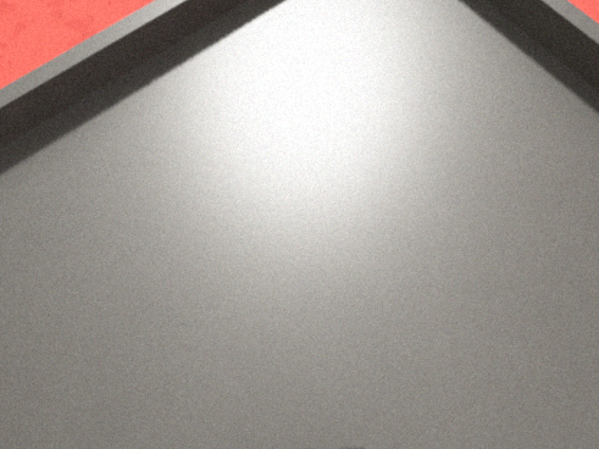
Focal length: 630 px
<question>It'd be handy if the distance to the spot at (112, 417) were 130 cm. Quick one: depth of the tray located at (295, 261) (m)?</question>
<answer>0.195 meters</answer>
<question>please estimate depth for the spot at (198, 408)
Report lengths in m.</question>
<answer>0.176 meters</answer>
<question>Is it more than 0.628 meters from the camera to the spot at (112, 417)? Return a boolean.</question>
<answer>False</answer>
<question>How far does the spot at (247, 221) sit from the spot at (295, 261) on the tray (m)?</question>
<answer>0.021 meters</answer>
